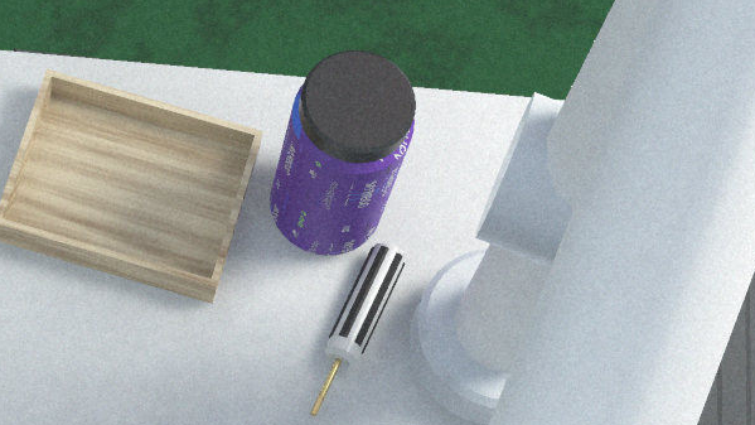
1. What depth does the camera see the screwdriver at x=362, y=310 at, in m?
1.065 m
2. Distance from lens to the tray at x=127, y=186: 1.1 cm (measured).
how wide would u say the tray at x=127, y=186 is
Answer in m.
0.127 m
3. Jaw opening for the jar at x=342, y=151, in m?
0.061 m
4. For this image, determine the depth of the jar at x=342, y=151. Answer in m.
0.978 m
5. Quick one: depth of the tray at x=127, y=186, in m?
Roughly 1.096 m. The 1.1 cm figure must have the wrong number or unit.
